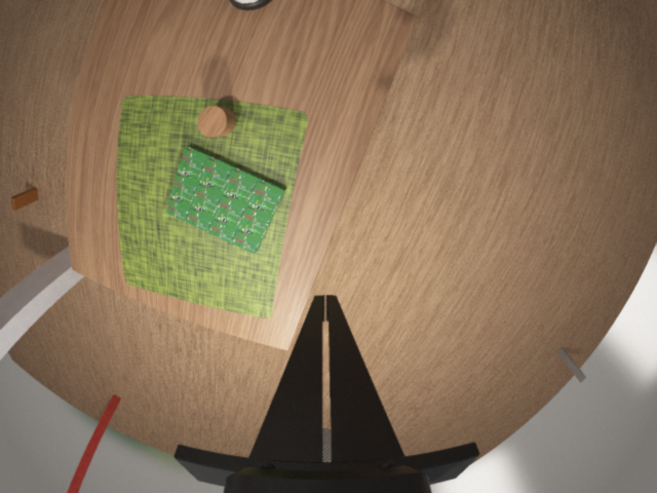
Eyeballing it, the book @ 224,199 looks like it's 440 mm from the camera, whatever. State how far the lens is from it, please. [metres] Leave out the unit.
0.458
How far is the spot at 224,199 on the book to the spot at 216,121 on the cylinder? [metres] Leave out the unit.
0.144
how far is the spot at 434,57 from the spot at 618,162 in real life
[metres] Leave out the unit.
1.939
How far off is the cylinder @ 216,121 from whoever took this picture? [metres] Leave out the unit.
0.367
